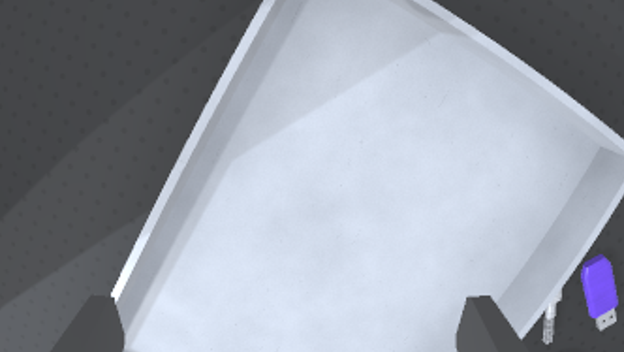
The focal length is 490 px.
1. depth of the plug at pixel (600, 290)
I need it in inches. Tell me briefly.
9.4 inches.
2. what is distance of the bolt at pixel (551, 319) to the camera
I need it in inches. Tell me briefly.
9.5 inches, roughly.
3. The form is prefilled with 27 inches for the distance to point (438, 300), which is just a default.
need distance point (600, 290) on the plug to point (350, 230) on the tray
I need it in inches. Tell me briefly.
approx 5.8 inches
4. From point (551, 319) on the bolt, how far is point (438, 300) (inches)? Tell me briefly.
Roughly 2.6 inches.
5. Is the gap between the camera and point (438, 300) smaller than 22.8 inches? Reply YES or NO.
YES
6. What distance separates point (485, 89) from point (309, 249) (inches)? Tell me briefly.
4.4 inches
